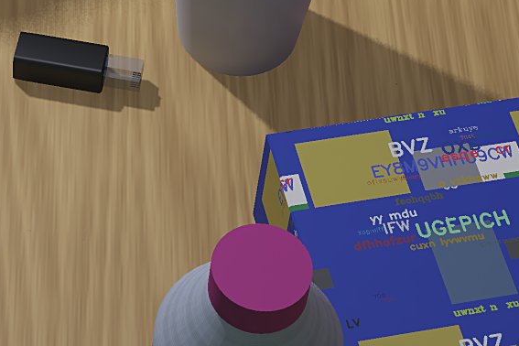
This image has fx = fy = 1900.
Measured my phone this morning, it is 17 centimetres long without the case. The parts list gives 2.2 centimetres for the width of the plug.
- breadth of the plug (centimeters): 2.2
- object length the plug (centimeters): 5.8
